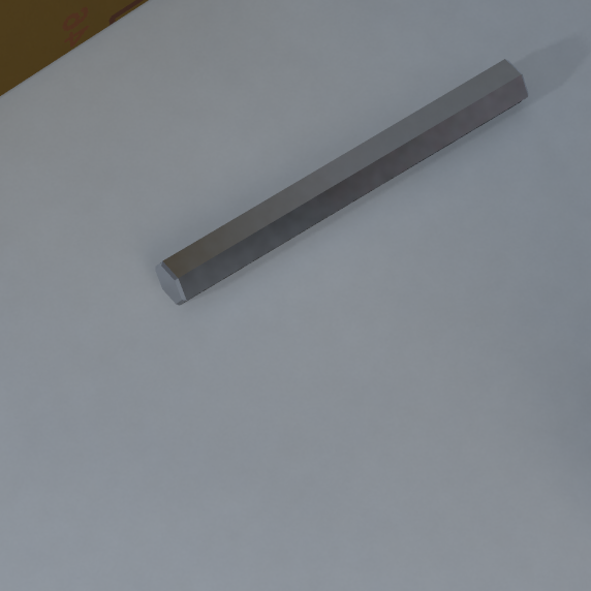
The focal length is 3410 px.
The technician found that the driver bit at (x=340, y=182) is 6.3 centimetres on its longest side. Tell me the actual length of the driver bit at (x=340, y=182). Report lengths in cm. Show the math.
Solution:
True size = 6.3 cm (given)
There's nothing to calculate: the length is 6.3 cm.
